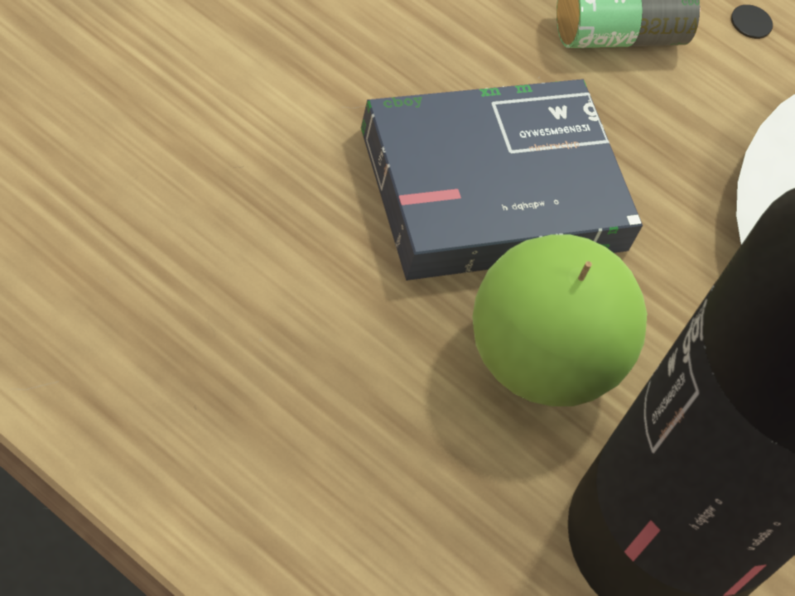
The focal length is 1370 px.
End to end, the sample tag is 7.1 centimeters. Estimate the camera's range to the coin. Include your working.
Real size ≈ 2.1 cm
Endpoints: (733, 12), (771, 31)
Size in the image = √((771 - 733)² + (31 - 12)²) = 42 px
Distance = focal length · real size / size in the image = 1370 · 2.1 / 42 = 68.5 cm
